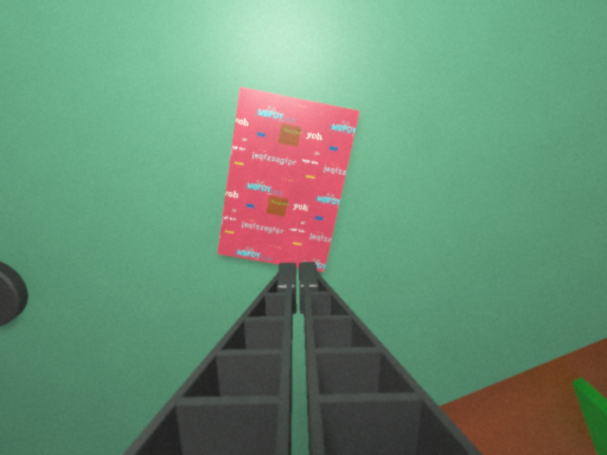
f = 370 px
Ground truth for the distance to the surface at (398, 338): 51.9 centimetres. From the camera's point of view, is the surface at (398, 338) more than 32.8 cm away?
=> Yes.
